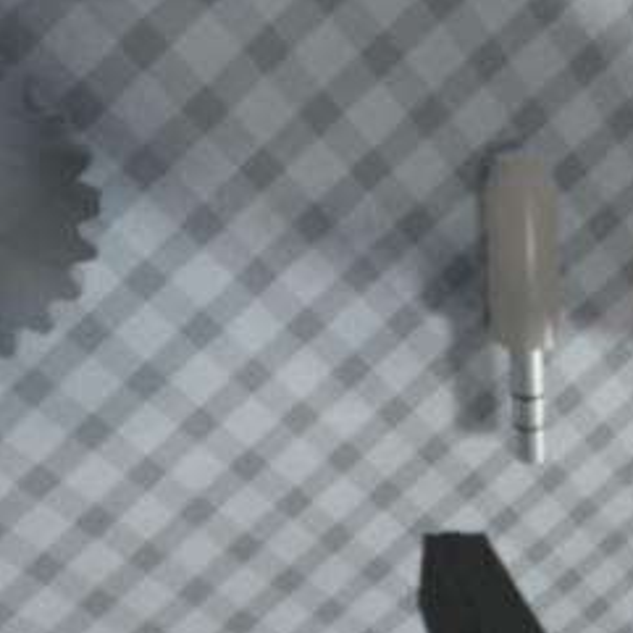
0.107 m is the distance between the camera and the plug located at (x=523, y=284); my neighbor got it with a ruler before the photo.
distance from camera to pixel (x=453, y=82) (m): 0.101
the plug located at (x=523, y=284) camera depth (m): 0.107
